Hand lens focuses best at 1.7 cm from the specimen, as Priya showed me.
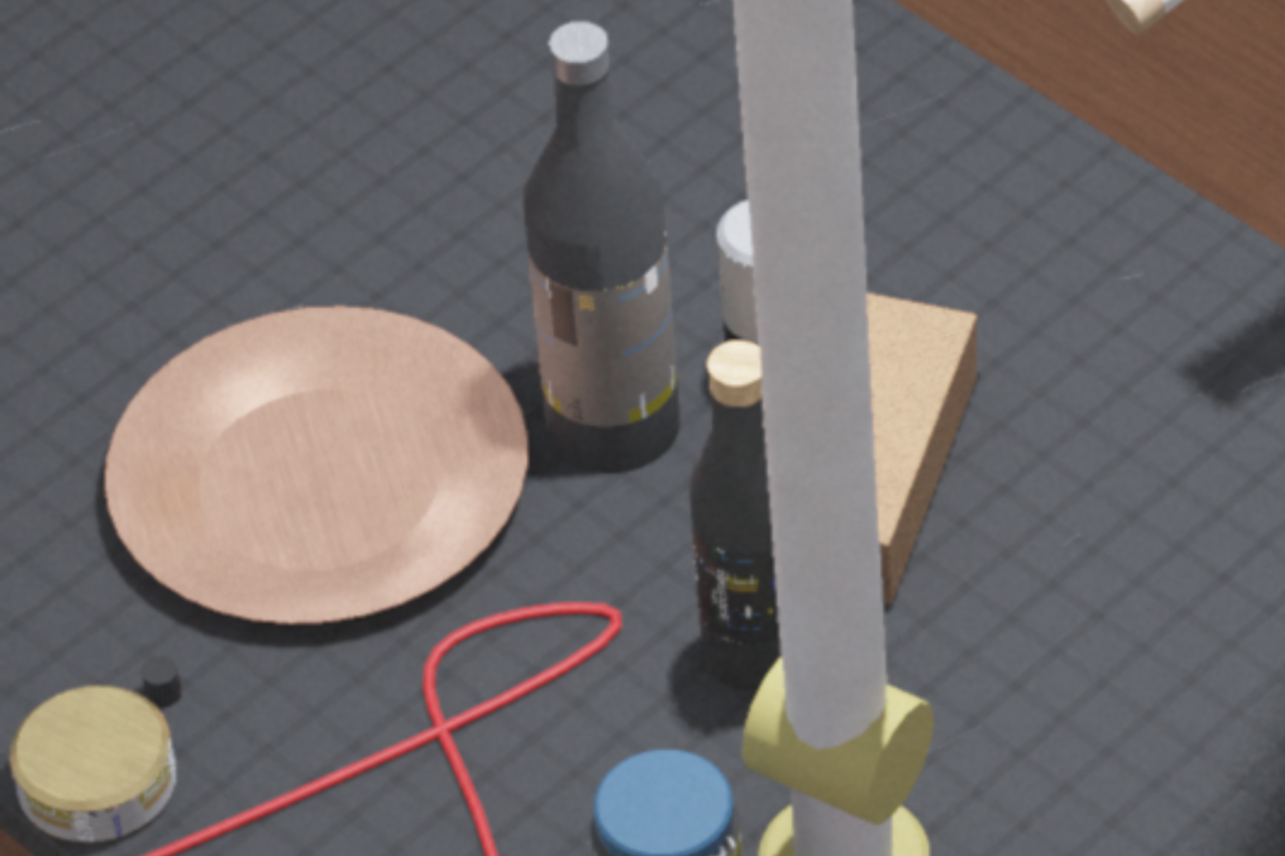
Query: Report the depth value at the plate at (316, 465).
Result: About 300 cm.
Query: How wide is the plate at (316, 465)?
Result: 24 cm, roughly.
